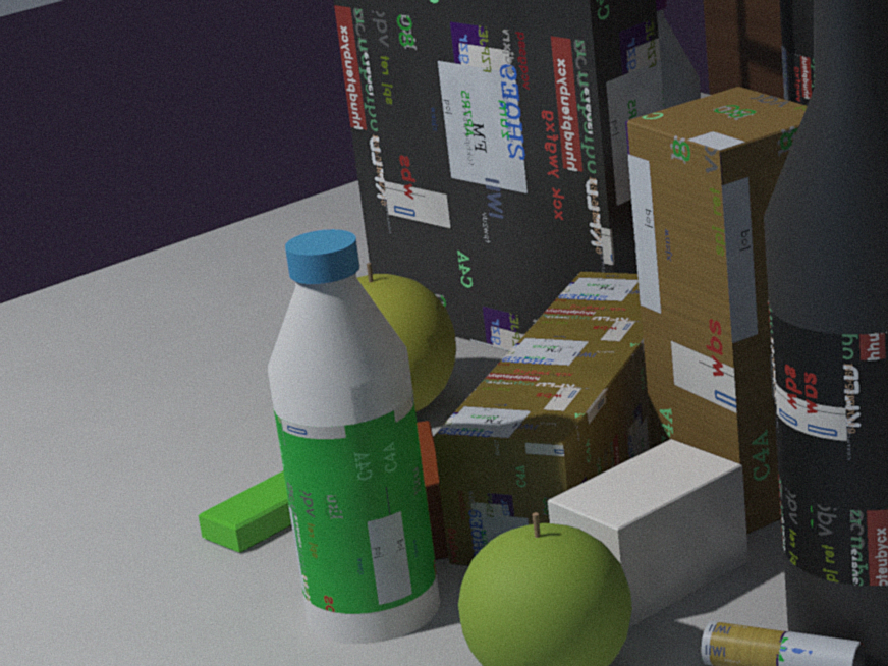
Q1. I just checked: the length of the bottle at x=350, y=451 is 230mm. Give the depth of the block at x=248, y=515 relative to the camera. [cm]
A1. 134.5 cm

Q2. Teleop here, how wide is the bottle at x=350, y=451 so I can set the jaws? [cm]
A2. 7.4 cm

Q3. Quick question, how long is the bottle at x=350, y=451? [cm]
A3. 23 cm

